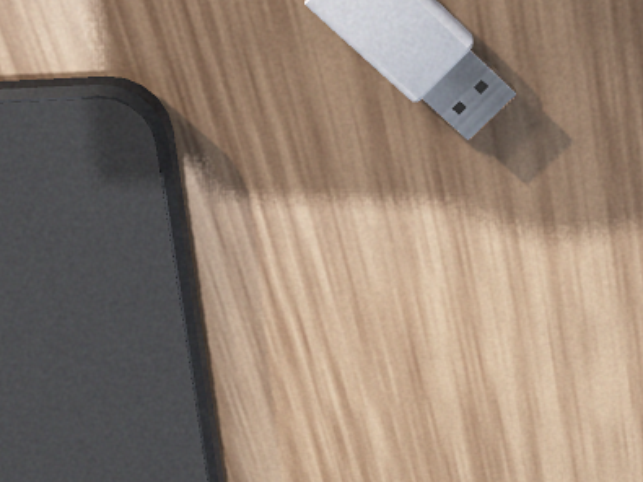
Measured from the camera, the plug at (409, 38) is 169 millimetres away.
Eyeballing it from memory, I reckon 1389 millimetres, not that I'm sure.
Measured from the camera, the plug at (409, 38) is 169 millimetres away.
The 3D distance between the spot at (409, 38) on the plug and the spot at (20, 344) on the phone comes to 98 millimetres.
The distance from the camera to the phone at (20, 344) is 201 millimetres.
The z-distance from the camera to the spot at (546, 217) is 191 millimetres.
